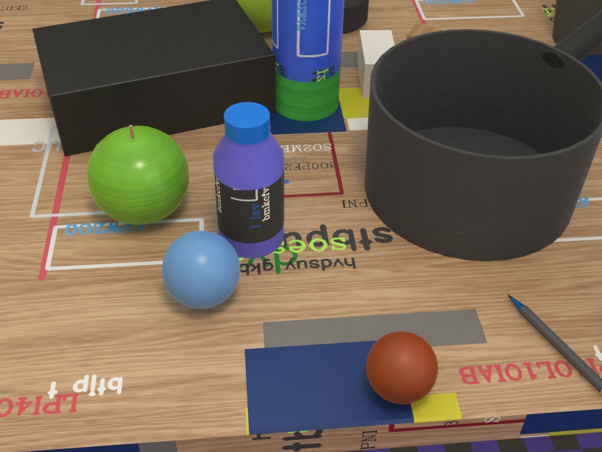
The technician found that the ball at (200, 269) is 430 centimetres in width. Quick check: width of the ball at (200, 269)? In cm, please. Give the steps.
430 centimetres can't be right, so I'll go by the picture.
Depth: about 50.9 cm
Edges: (161, 269), (240, 269)
Size in pixels = 240 - 161 = 79 px
Focal length: about 780 px
Physical size = depth * size in pixels / focal length = 50.9 * 79 / 780 = 5.2 cm
